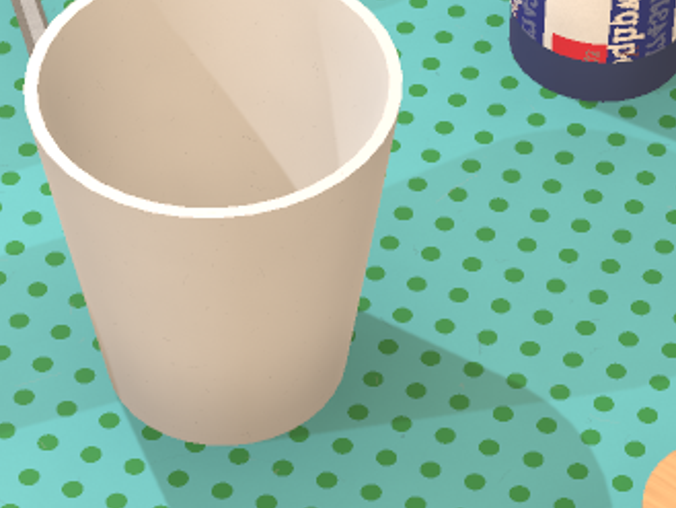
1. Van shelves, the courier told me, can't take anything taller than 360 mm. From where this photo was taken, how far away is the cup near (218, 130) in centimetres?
73.2cm
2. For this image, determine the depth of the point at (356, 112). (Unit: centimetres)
70.3cm
